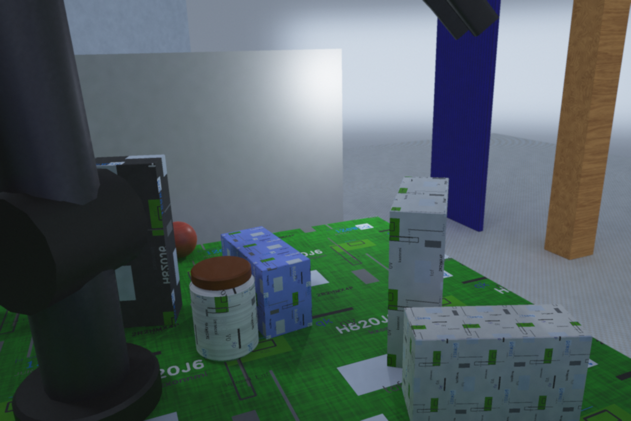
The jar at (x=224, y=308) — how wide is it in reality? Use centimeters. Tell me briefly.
That'd be about 7.4 centimetres.
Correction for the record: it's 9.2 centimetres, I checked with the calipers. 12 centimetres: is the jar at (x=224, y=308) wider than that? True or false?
false
